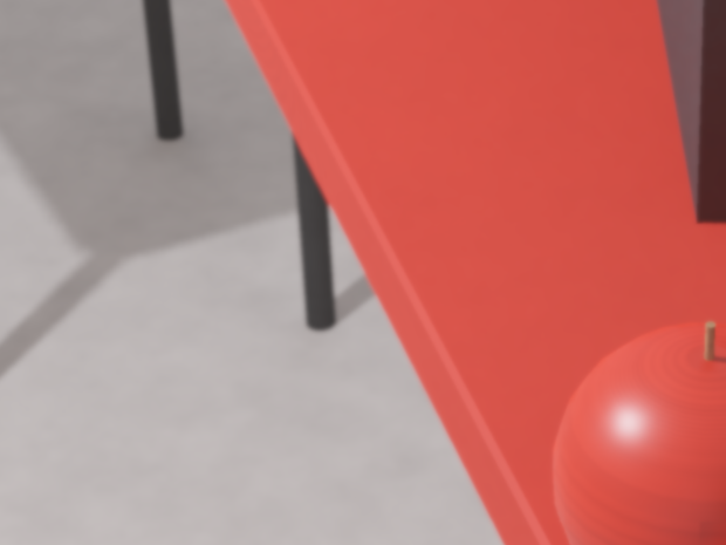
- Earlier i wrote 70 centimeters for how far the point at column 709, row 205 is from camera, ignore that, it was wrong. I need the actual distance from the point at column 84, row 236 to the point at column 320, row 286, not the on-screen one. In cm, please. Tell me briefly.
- Looks like 29.3 cm.
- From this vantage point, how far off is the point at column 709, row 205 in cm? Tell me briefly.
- Roughly 81.3 cm from the viewpoint.
